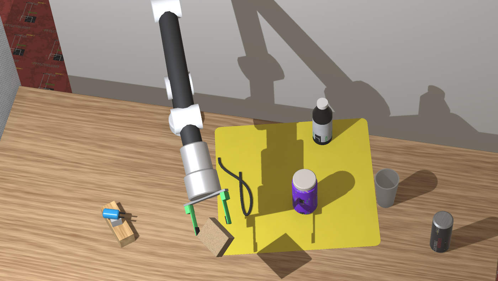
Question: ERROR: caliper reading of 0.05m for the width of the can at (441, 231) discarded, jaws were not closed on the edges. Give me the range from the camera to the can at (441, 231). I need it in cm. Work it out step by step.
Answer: Physical size ≈ 5.3 cm
Opposite edges: (431, 230), (451, 233)
Size in the image = √((451 - 431)² + (233 - 230)²) = 20 px
Focal length ≈ 1420 px
Depth = focal length × physical size / size in the image = 1420 × 5.3 / 20 = 376.3 cm
